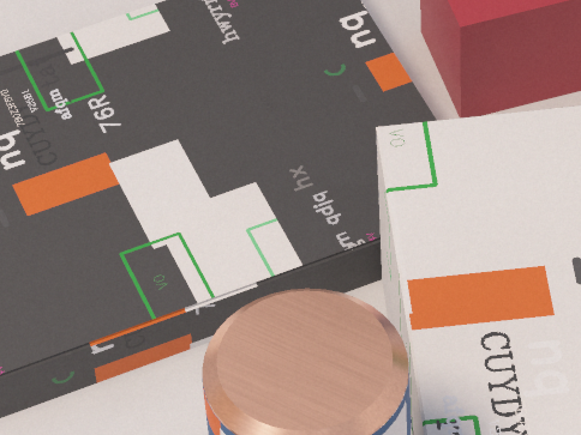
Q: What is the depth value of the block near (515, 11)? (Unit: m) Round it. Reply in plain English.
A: The block near (515, 11) is at a depth of 0.96 m.
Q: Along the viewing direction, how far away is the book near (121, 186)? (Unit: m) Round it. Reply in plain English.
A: The camera sees the book near (121, 186) at a depth of 0.96 m.
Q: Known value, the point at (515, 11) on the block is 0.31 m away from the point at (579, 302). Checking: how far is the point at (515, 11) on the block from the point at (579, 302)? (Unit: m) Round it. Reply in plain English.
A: Going straight from the point at (515, 11) on the block to the point at (579, 302) covers 0.31 m.
